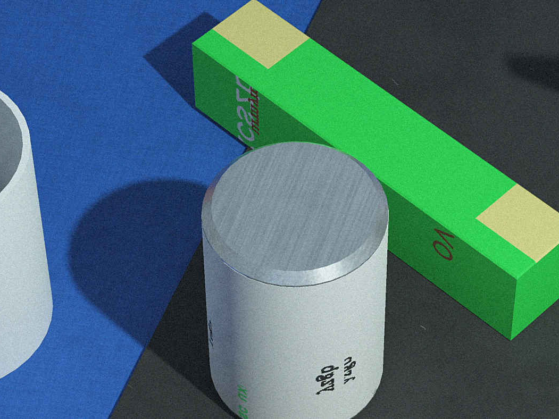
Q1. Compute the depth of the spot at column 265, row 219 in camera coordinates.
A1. 0.943 meters

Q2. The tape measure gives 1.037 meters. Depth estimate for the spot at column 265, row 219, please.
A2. 1.037 meters

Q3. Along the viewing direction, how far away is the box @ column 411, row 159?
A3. 1.152 meters

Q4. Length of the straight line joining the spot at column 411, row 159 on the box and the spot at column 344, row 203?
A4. 0.117 meters

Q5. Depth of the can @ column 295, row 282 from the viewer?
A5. 1.019 meters

